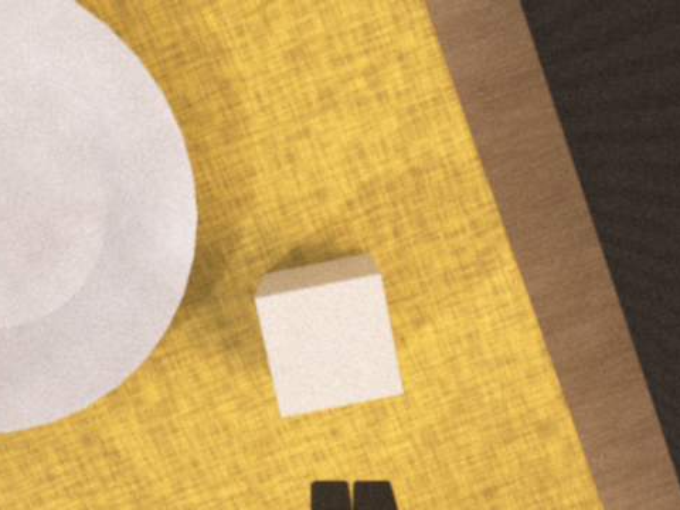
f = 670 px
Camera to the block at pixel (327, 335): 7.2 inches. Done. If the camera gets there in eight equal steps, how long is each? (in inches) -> 0.9 inches.
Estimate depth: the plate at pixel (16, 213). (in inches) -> Approx. 8.1 inches.
